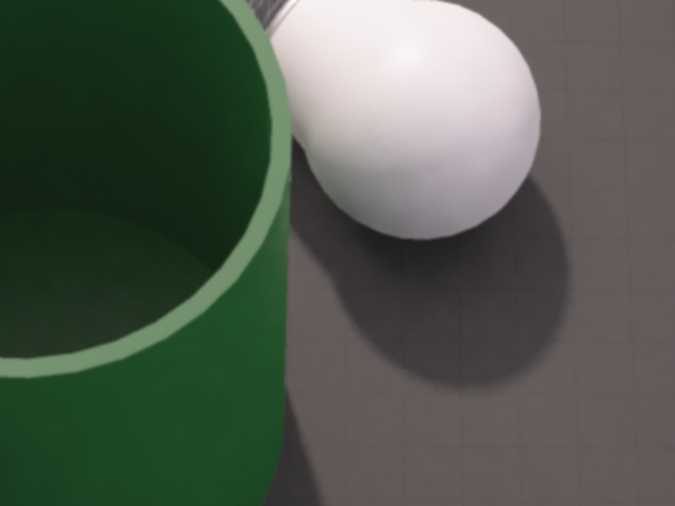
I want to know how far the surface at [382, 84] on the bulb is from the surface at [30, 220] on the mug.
Approximately 7.3cm.
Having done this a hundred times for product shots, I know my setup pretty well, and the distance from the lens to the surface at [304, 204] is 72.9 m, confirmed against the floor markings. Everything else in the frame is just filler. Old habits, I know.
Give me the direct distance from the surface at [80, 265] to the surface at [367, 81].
Approximately 6.5cm.
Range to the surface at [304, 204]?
Roughly 72.9cm. The 72.9 m figure must have the wrong number or unit.
